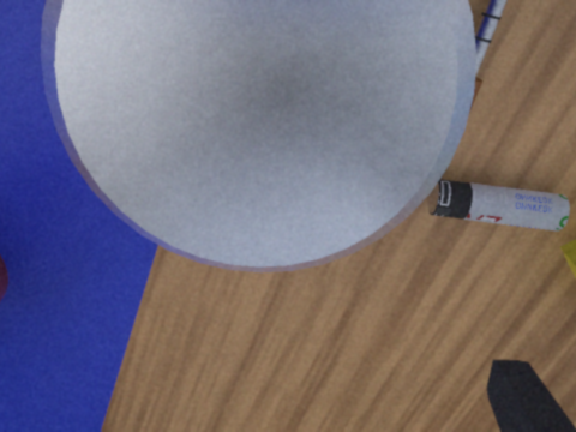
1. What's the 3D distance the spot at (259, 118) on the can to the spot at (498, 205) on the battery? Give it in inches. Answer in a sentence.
It's about 5.6 inches.
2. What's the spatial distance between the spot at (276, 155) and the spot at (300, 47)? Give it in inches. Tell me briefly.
roughly 0.7 inches
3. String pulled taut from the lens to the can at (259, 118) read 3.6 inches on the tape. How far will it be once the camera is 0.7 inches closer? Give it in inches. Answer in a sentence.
It works out to 2.9 inches.
